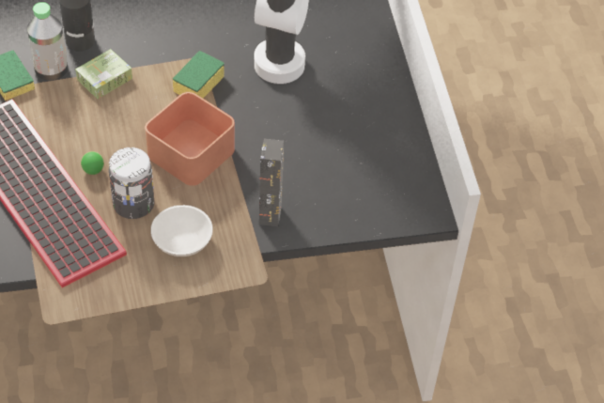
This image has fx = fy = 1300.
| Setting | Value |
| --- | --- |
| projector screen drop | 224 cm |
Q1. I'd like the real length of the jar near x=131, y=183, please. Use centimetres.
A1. 13 cm

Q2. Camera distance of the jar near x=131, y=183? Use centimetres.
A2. 227 cm

